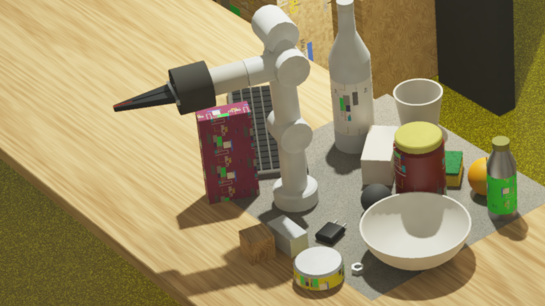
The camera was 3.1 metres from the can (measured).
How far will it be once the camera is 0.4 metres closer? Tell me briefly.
That would be 2.7 metres.
